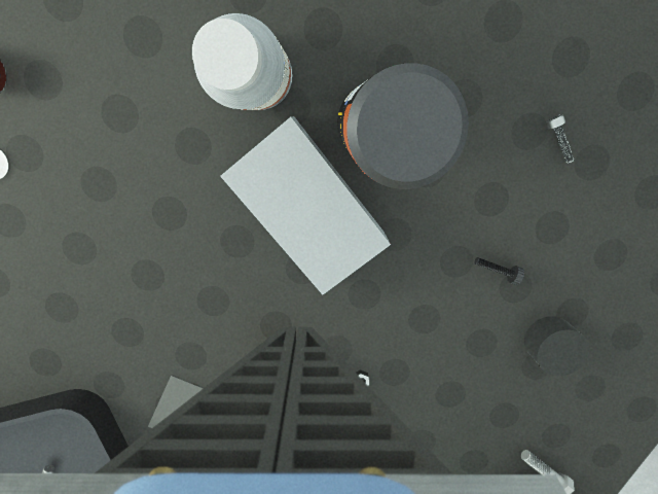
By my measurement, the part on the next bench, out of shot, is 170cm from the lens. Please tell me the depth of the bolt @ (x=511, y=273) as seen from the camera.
Maybe 34.1cm.

